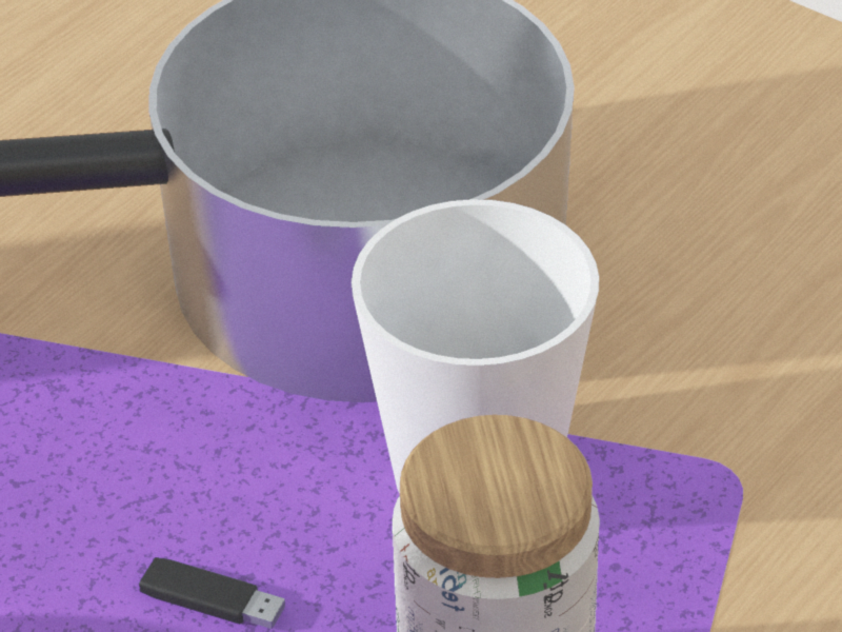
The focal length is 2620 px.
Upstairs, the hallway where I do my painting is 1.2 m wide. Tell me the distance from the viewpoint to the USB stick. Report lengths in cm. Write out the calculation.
Real size ≈ 5.5 cm
Endpoints: (144, 573), (280, 614)
Size in pixels = √((280 − 144)² + (614 − 573)²) = 142 px
Depth = focal length × real size ÷ size in pixels = 2620 × 5.5 ÷ 142 = 101.5 cm
